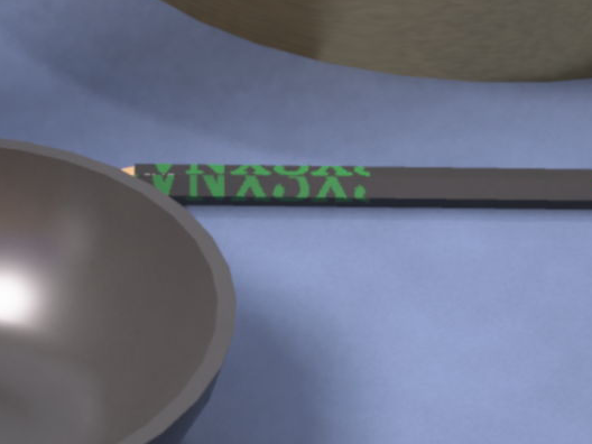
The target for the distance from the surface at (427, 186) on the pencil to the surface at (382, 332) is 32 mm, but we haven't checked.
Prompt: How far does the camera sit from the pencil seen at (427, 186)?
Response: About 453 mm.

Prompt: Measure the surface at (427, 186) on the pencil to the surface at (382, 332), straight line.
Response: approx 43 mm

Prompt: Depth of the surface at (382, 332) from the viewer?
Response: I'd say 421 mm.

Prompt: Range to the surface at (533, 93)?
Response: The surface at (533, 93) sits about 497 mm away.

